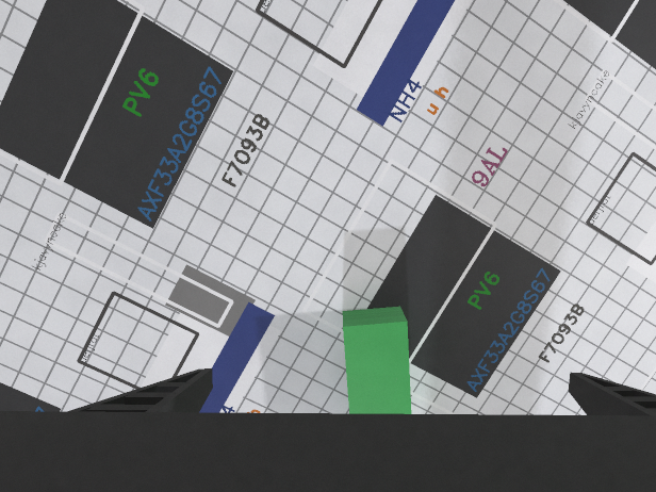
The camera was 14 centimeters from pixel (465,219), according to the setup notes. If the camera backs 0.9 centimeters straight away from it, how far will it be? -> 14.9 centimeters.
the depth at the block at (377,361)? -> 13.4 centimeters.
